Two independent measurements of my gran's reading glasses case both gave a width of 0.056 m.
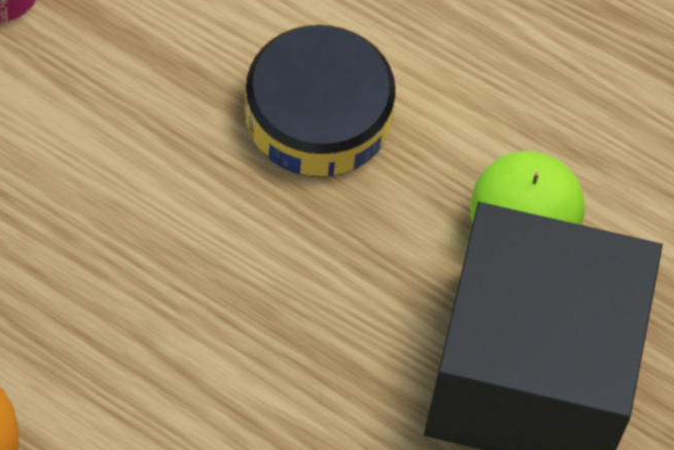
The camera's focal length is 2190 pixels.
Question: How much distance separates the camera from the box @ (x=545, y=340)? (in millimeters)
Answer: about 1112 mm

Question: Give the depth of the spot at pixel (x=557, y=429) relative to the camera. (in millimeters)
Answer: about 1127 mm

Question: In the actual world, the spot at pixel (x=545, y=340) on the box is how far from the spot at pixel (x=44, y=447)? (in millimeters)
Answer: about 273 mm

